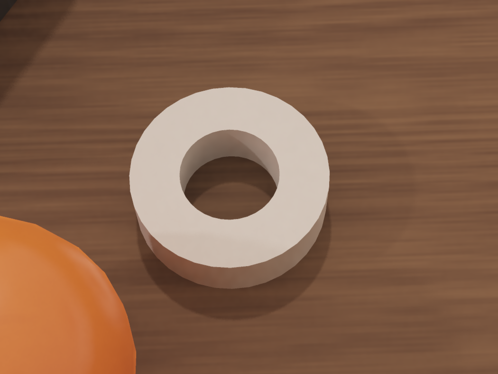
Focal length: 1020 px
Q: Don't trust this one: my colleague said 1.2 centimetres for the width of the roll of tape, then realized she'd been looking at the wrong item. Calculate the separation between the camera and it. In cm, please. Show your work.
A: Actual span ~ 6.3 cm
Endpoints: (135, 212), (328, 162)
Span in pixels = sqrt((328 - 135)**2 + (212 - 162)**2) = 199 px
Depth = focal length * actual span / span in pixels = 1020 * 6.3 / 199 = 32.3 cm
